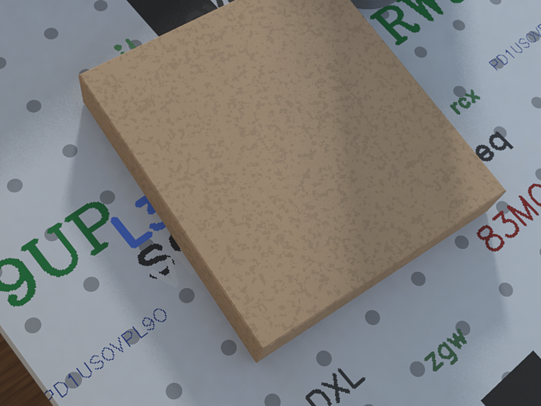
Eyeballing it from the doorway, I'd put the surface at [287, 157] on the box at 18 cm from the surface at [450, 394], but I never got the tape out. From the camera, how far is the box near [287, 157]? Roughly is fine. 40 cm
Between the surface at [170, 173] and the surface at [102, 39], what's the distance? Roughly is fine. 11 cm
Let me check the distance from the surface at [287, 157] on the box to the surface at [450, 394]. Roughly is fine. 14 cm
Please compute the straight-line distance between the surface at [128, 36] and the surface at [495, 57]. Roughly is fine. 22 cm
